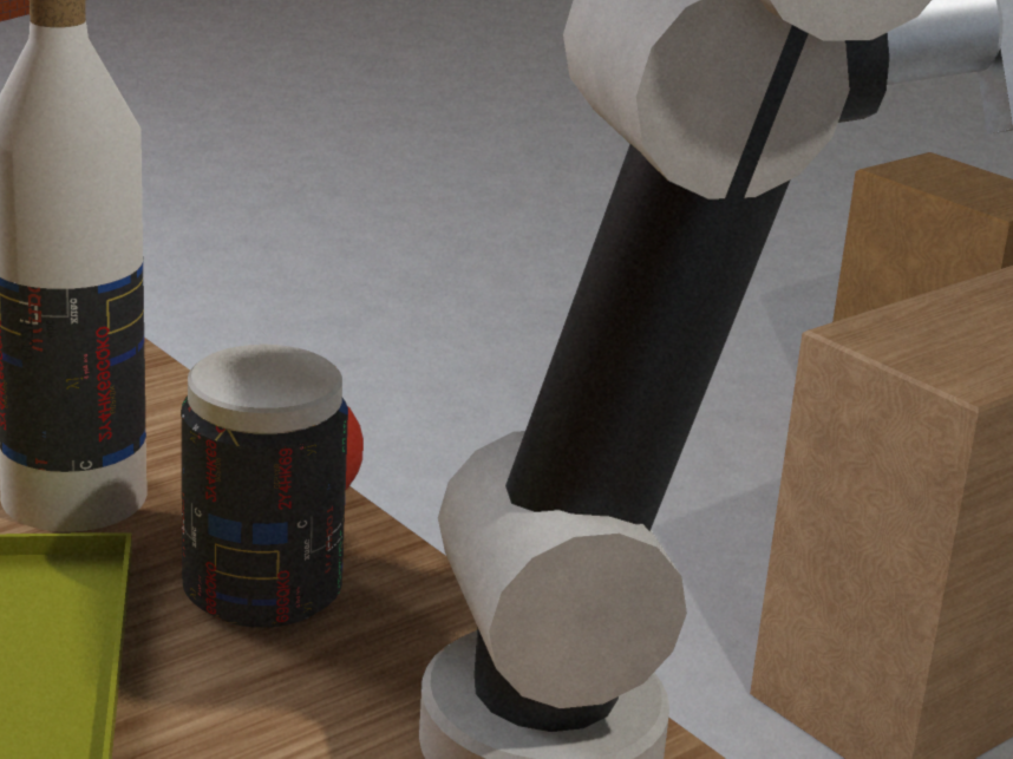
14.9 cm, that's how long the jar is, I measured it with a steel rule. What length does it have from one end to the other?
14.9 cm
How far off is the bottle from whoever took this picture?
93.4 cm
